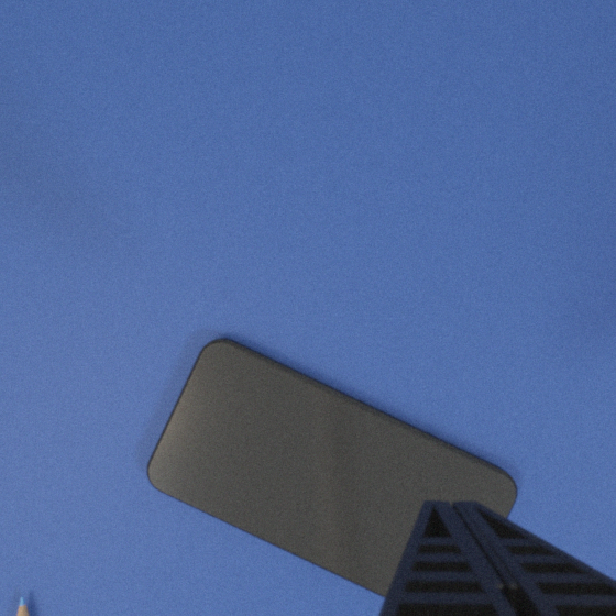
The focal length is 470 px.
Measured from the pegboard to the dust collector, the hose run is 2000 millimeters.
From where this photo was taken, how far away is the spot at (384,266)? 205 millimeters, roughly.
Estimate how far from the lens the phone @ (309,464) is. 200 millimeters.
